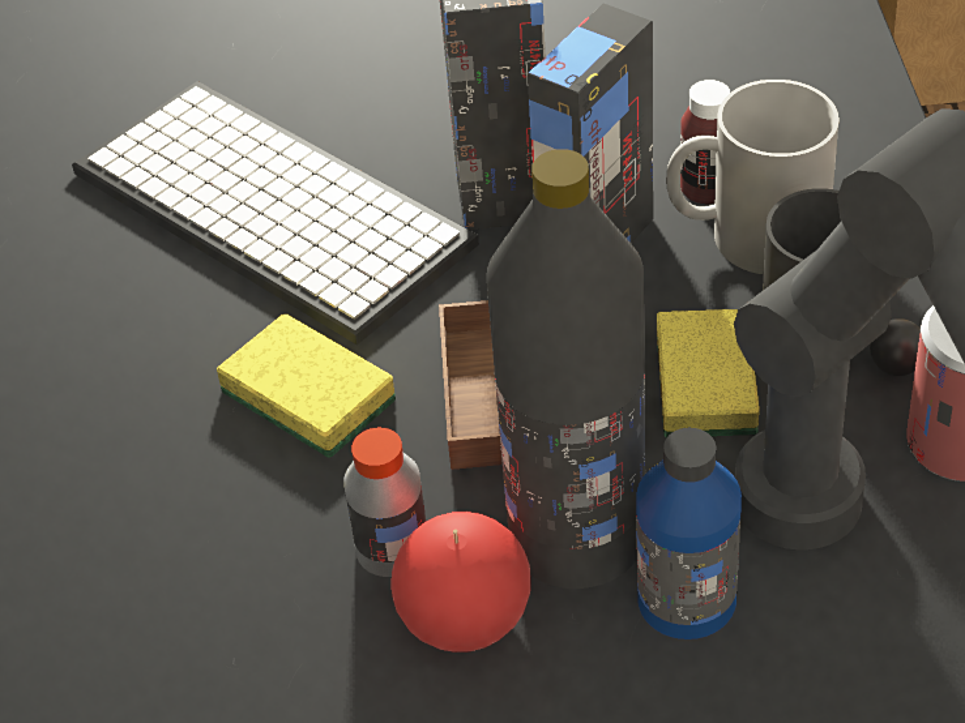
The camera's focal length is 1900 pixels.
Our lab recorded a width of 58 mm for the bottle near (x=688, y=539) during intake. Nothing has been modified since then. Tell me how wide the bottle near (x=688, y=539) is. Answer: 58 mm
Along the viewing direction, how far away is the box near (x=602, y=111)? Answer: 1258 mm
